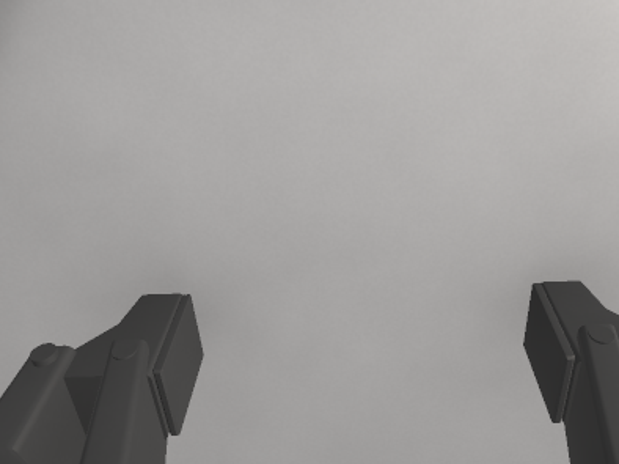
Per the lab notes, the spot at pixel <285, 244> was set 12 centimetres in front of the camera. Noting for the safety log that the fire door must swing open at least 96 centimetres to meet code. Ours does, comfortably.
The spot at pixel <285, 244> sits 12 centimetres from the camera.
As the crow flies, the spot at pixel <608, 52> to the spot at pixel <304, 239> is 7 centimetres.
